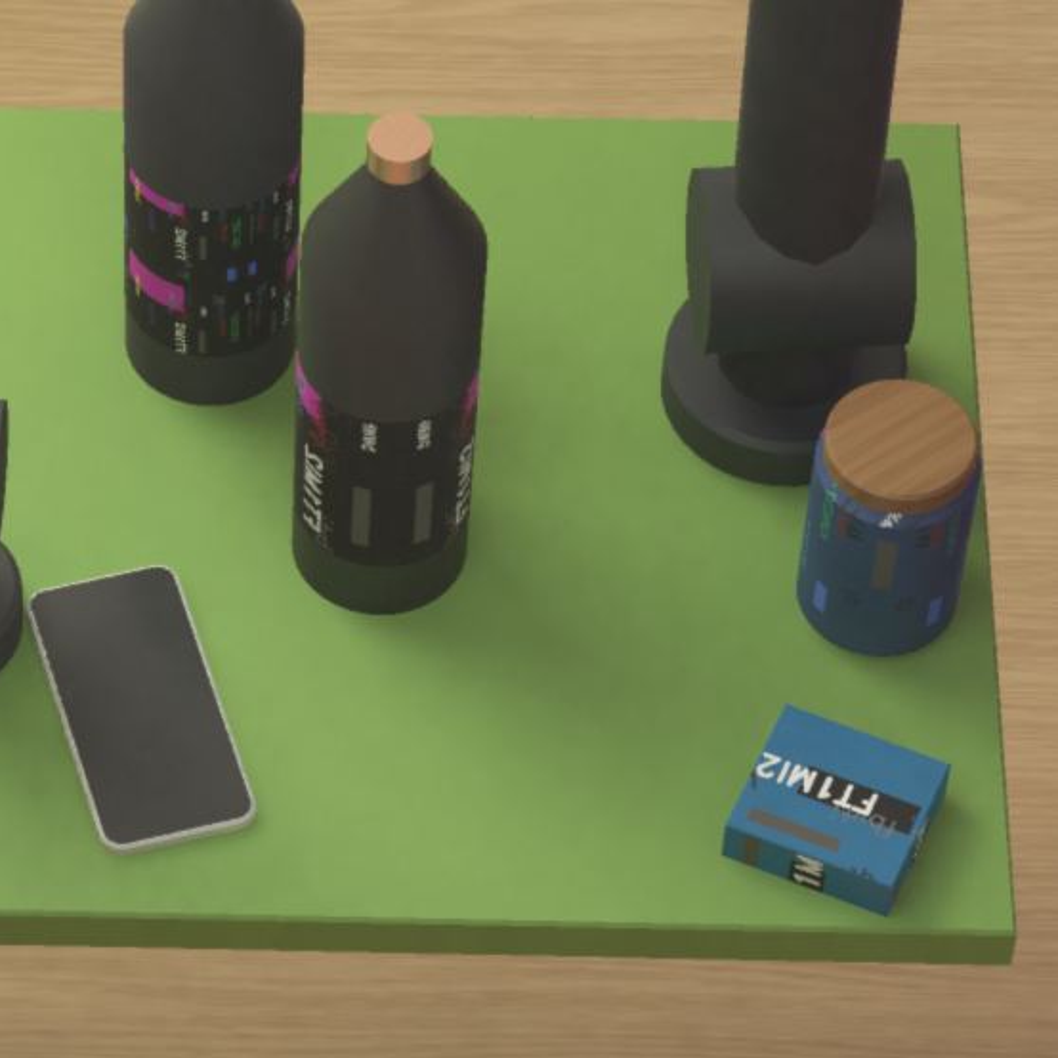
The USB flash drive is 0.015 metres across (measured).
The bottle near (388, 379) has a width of 0.09 metres.
